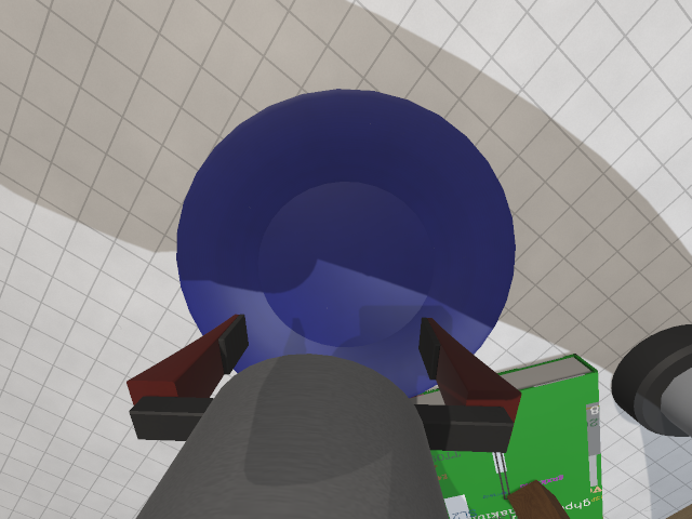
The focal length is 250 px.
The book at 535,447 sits 7.9 in from the camera.
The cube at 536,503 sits 7.9 in from the camera.
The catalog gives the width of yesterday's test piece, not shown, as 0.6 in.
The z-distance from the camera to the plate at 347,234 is 6.5 in.
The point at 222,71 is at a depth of 5.5 in.
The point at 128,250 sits 6.8 in from the camera.
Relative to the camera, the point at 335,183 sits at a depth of 6.1 in.
